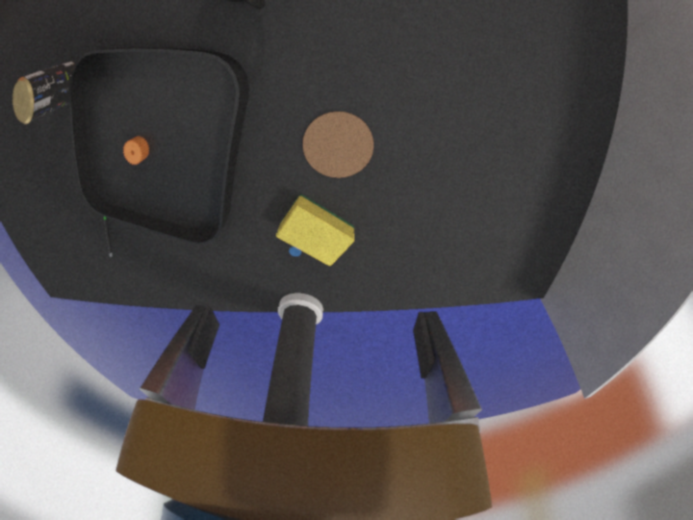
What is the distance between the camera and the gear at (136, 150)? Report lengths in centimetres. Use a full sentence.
The camera is separated from the gear at (136, 150) by 30.2cm.

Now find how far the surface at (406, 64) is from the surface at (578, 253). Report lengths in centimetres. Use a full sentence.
Measured point to point, the surface at (578, 253) and the surface at (406, 64) are 47.2cm apart.

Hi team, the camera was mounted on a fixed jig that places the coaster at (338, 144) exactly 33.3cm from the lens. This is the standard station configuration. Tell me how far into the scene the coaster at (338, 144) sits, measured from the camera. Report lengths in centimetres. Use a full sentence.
The range from the camera to the coaster at (338, 144) is 33.3cm.

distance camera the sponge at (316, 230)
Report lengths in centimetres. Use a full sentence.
Relative to the camera, the sponge at (316, 230) sits at a depth of 38.2cm.

